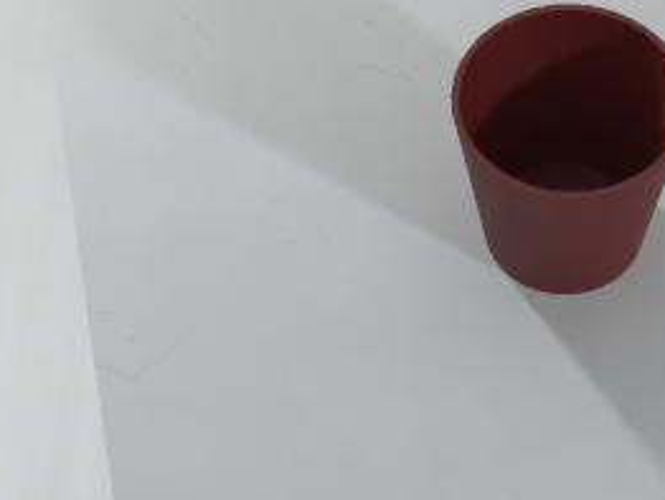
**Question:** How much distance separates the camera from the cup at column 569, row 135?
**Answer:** Approx. 154cm.

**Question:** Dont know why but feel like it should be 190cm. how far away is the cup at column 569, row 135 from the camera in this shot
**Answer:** Approx. 154cm.

